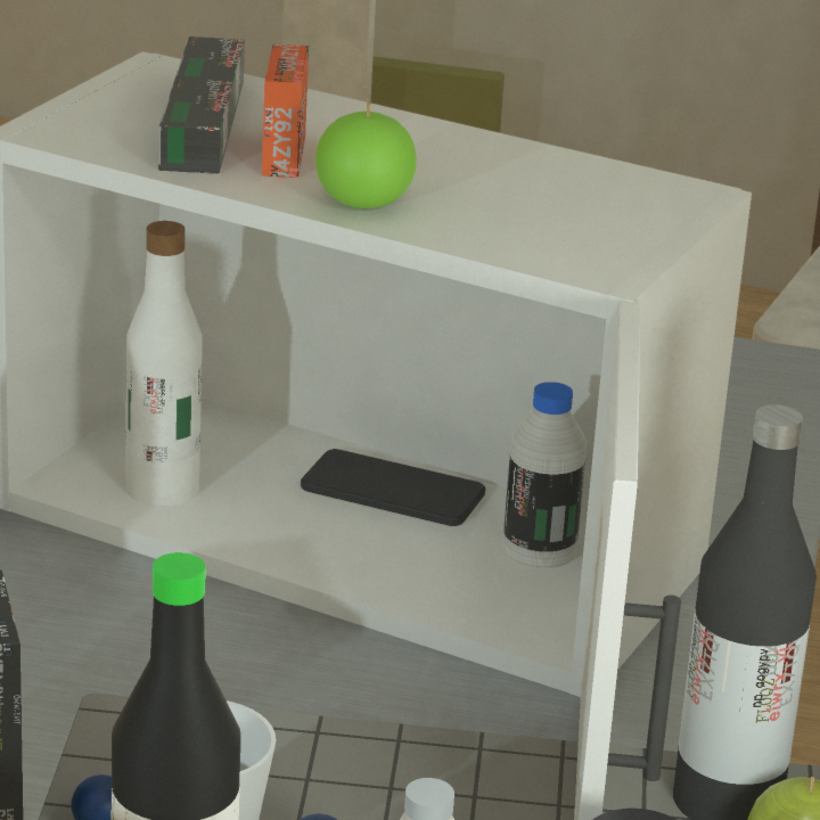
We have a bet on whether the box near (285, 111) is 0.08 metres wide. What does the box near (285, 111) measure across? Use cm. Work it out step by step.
Distance ~ 192.5 cm
Edges: (264, 109), (305, 111)
Apparent size = sqrt((305 - 264)**2 + (111 - 109)**2) = 41 px
Focal length ~ 2630 px
Actual size = distance * apparent size / focal length = 192.5 * 41 / 2630 = 3.0 cm
